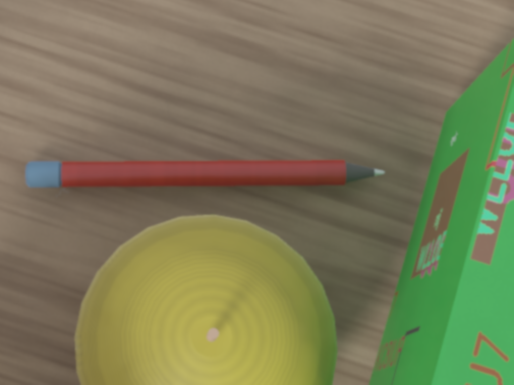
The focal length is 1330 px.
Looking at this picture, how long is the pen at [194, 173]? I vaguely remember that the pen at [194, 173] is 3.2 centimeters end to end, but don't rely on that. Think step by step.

Depth ≈ 39.6 cm
Endpoints: (25, 174), (384, 172)
Size in pixels = √((384 - 25)² + (174 - 172)²) = 359 px
Physical size = depth × size in pixels / focal length = 39.6 × 359 / 1330 = 10.7 cm
